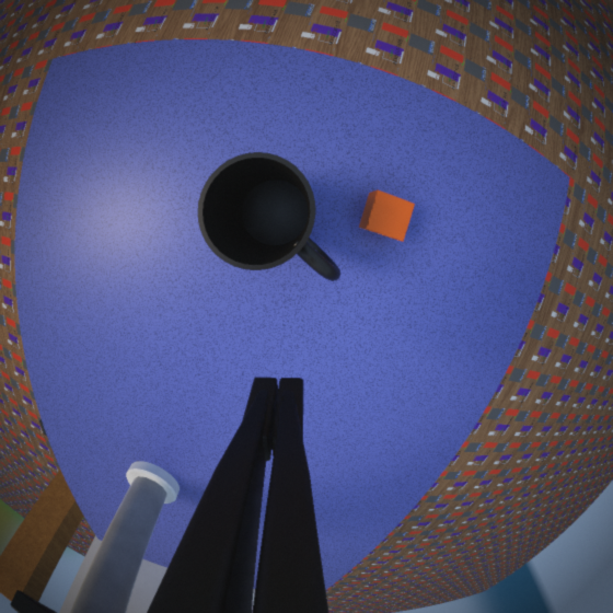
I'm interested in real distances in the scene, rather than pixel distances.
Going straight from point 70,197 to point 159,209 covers 0.129 meters.
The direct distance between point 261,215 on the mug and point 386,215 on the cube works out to 0.109 meters.
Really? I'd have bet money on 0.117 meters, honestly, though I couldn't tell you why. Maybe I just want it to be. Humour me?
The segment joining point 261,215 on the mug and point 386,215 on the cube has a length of 0.109 meters.
